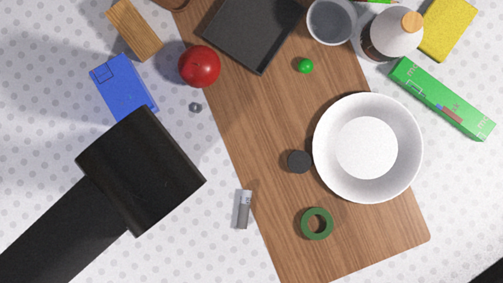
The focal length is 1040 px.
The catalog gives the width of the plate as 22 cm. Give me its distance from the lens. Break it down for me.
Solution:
Actual size = 22.0 cm (given)
Edge pixels: (312, 147), (422, 147)
Size in pixels = 422 − 312 = 110 px
Distance = focal length × actual size / size in pixels = 1040 × 22.0 / 110 = 208.0 cm
